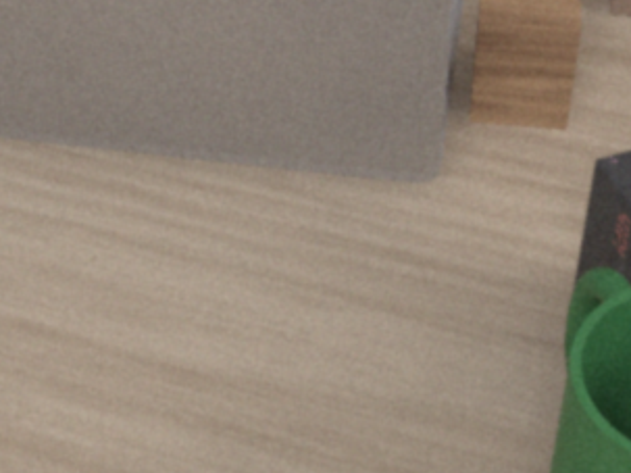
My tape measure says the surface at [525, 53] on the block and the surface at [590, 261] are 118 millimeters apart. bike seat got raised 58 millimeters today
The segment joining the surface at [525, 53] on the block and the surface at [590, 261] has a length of 118 millimeters.
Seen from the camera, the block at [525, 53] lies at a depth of 717 millimeters.
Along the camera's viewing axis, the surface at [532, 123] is 745 millimeters out.
